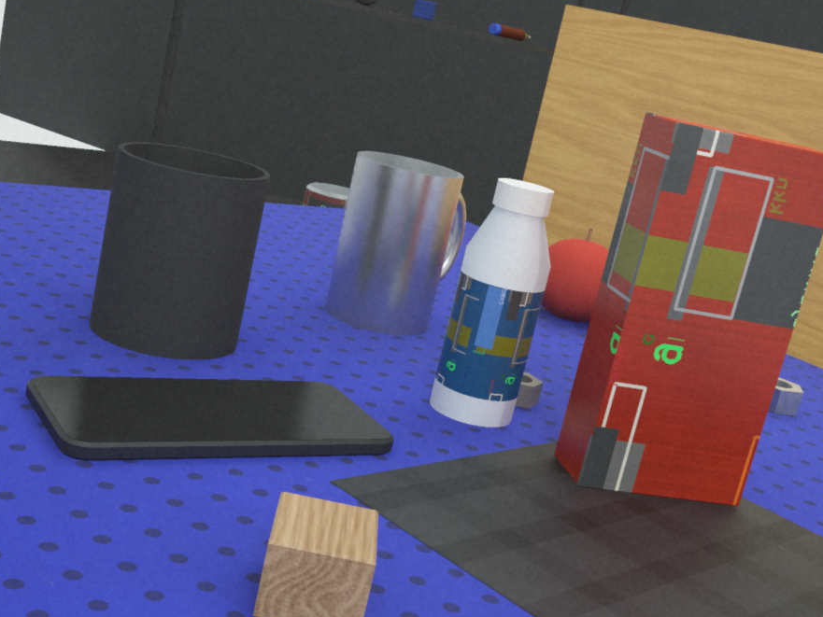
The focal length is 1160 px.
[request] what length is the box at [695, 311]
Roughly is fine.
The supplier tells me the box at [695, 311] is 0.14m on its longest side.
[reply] 0.14m
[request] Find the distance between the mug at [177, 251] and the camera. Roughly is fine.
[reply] about 0.46m
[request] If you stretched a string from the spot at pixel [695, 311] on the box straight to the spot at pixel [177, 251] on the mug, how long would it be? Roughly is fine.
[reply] about 0.2m
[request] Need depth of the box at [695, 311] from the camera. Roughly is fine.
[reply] about 0.43m
